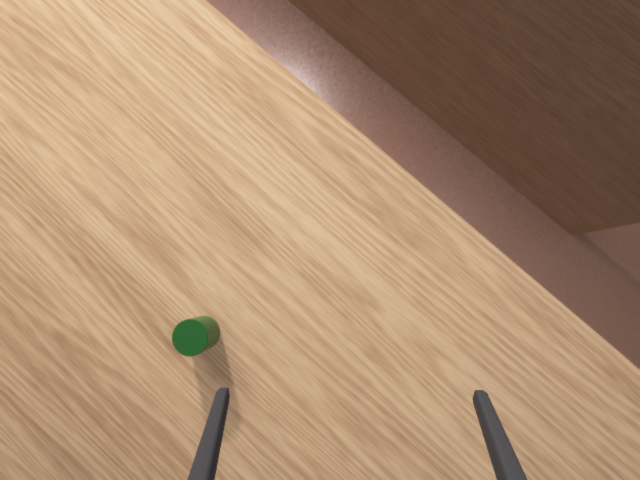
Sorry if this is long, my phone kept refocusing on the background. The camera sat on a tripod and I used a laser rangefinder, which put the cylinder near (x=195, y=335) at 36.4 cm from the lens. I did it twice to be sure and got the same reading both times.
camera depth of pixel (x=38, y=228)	41.5 cm
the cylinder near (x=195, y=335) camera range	36.4 cm
